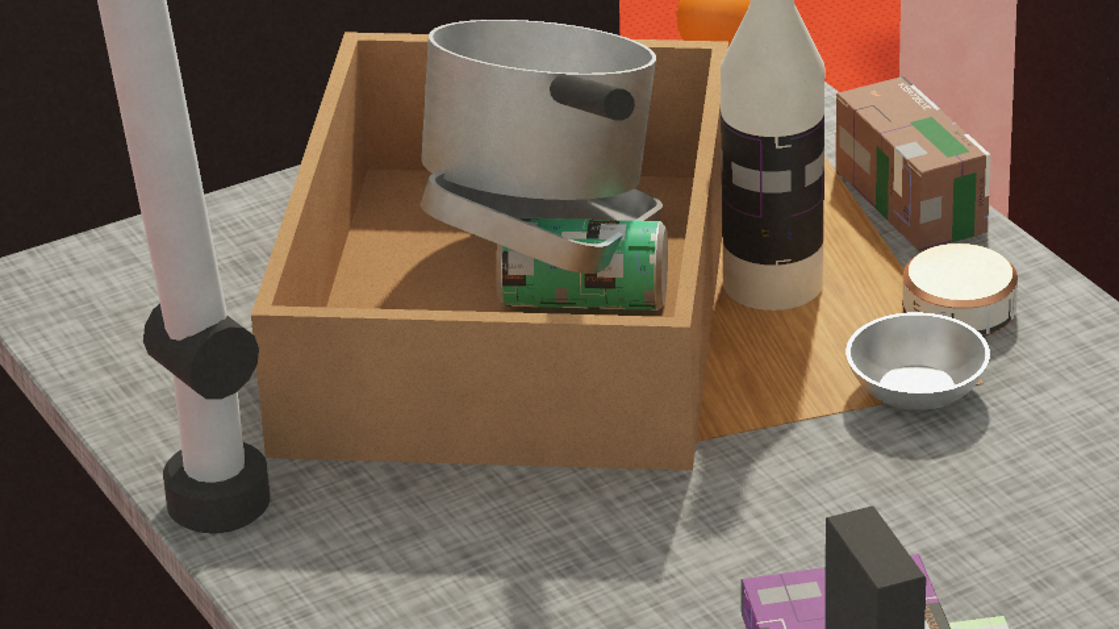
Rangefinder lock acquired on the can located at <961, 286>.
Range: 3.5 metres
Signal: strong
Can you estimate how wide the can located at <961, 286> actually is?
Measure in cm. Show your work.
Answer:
Distance = 350.0 cm (given)
Edge pixels: (904, 268), (1015, 301)
Size in pixels = √((1015 - 904)² + (301 - 268)²) = 116 px
Focal length ≈ 3390 px
True size = distance × size in pixels / focal length = 350.0 × 116 / 3390 = 12.0 cm
